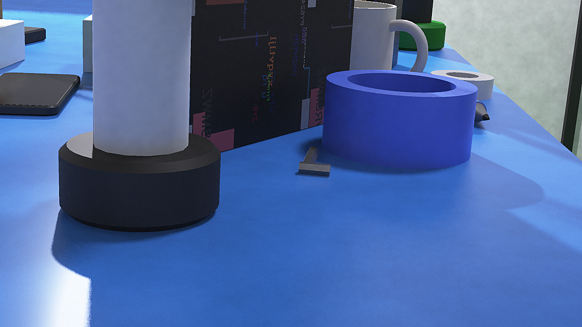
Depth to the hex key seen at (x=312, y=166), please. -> 529 millimetres
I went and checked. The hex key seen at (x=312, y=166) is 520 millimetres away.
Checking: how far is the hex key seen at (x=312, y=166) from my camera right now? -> 520 millimetres
